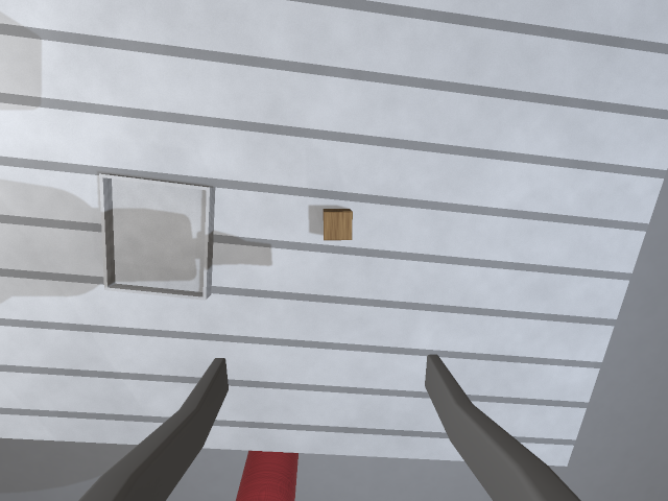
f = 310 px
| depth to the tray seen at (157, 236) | 26.4 centimeters |
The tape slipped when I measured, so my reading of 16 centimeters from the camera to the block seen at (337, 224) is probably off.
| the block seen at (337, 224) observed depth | 24.8 centimeters |
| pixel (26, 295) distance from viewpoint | 27.5 centimeters |
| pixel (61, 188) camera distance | 25.5 centimeters |
